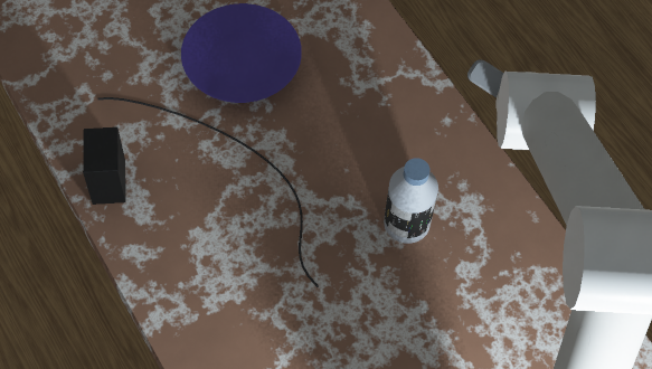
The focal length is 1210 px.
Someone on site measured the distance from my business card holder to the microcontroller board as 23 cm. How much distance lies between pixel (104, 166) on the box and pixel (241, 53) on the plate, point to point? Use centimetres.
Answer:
Approximately 29 cm
